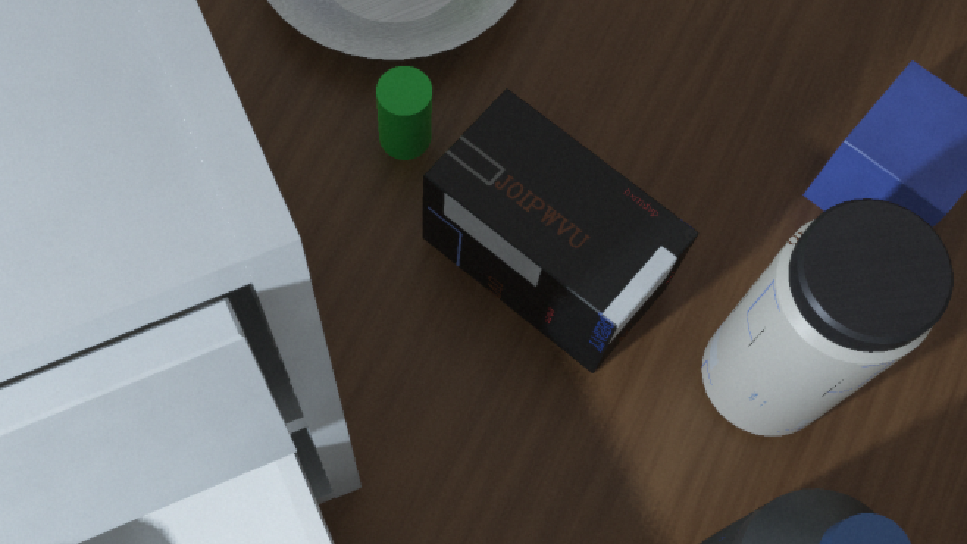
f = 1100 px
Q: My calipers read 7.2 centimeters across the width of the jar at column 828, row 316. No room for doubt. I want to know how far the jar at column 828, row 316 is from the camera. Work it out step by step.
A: True span ≈ 7.2 cm, as given
Endpoints: (777, 253), (869, 379)
Span in the image = √((869 - 777)² + (379 - 253)²) = 156 px
Distance from the camera = focal length × true span / span in the image = 1100 × 7.2 / 156 = 50.8 cm
